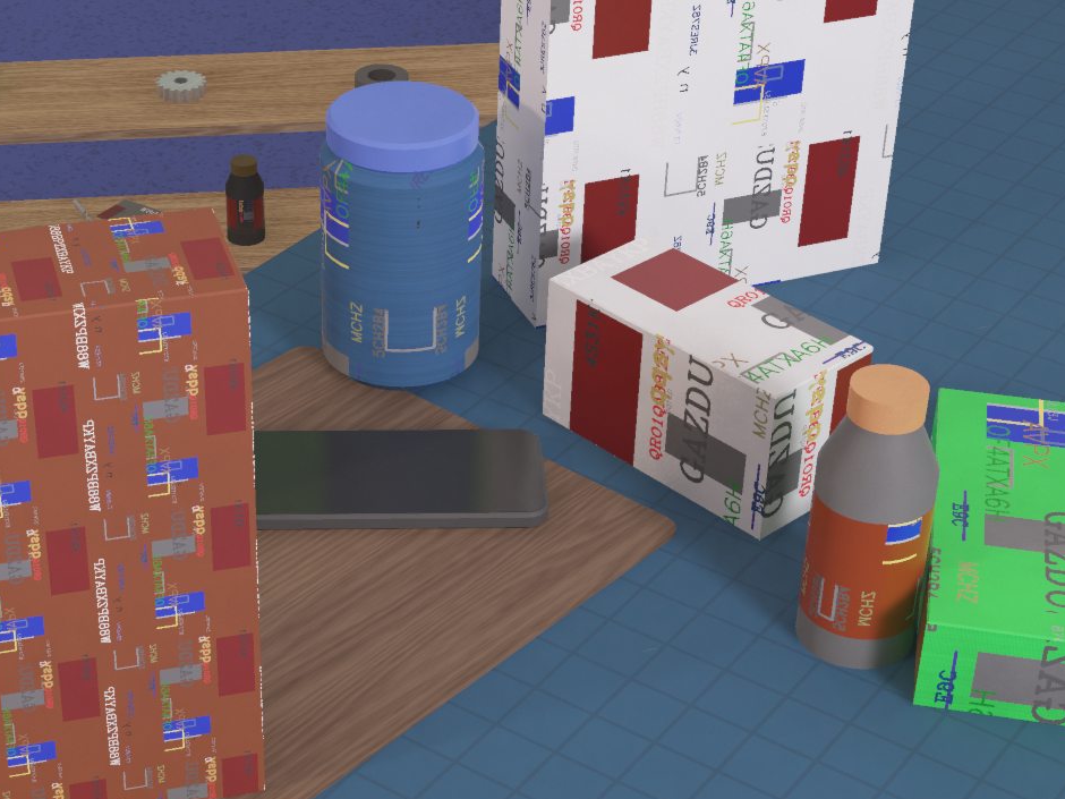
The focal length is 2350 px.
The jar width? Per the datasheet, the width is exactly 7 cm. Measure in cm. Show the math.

Real size ≈ 7.0 cm (from the question)
Answer: 7.0 cm
